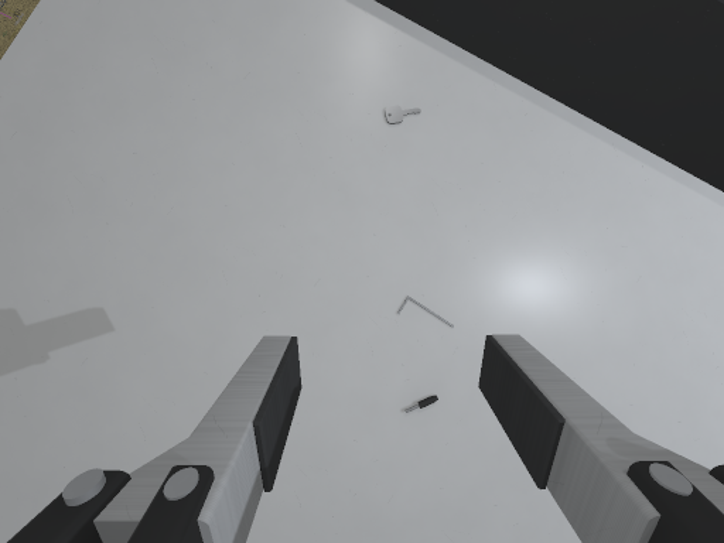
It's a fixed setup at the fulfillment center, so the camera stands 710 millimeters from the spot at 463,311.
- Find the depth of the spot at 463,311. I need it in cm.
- 71 cm
